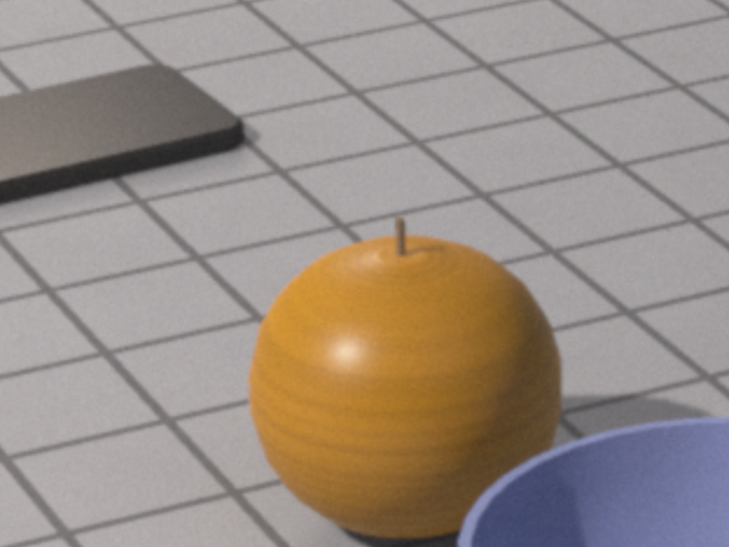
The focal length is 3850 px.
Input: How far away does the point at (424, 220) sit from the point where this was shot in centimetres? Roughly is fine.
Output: ~122 cm.
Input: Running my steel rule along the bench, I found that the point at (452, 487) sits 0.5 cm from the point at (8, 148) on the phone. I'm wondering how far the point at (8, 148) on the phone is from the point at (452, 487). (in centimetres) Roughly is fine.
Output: That 0.5 cm doesn't fit this picture. I'd estimate 32 cm.
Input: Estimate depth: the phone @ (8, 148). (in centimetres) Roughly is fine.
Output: ~126 cm.
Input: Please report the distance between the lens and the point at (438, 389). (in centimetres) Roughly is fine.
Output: ~98 cm.
